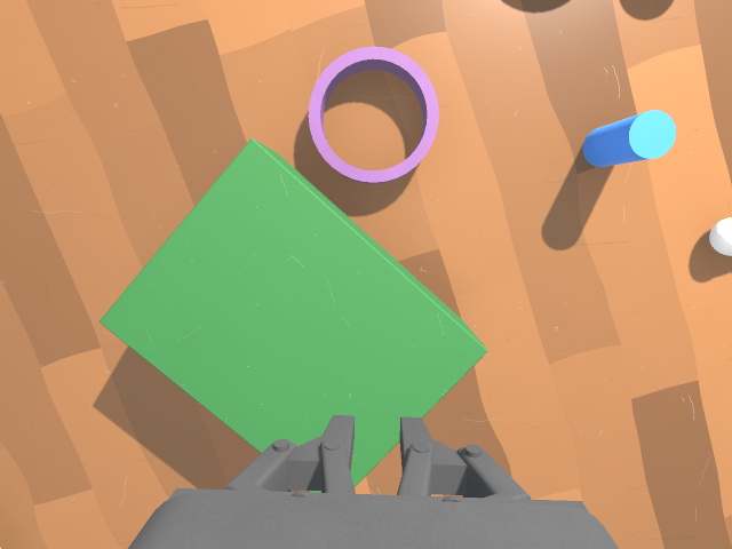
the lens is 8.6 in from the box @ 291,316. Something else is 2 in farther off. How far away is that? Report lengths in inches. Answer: 10.6 in
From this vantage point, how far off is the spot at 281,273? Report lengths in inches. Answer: Around 8.5 in
